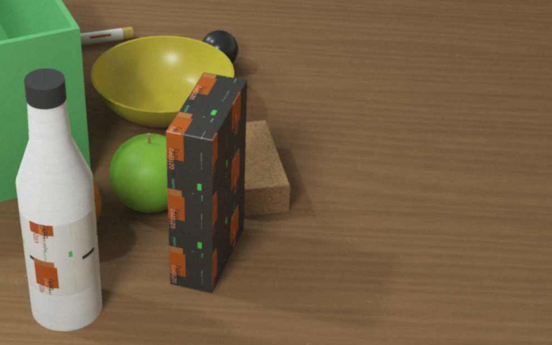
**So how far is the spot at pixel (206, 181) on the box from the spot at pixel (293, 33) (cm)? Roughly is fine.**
47 centimetres.

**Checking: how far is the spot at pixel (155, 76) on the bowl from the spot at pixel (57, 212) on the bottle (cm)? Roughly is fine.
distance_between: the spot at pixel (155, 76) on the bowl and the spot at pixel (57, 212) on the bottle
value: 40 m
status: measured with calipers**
That 40 m doesn't fit this picture. I'd estimate 40 centimetres.

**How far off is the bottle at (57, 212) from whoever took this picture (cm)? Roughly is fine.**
91 centimetres.

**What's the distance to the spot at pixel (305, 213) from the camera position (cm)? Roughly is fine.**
112 centimetres.

